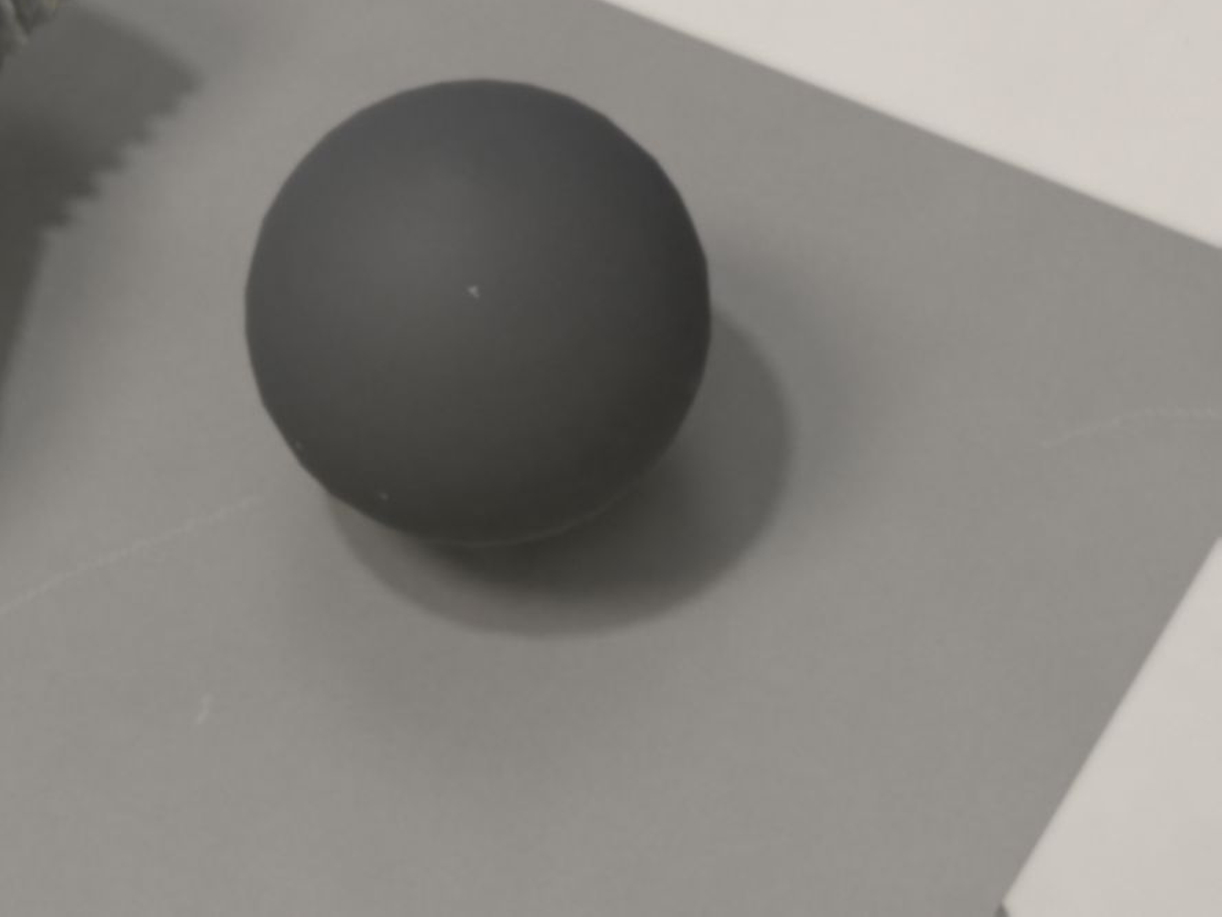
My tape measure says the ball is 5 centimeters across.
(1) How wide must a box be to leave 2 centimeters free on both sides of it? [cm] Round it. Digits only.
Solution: 9
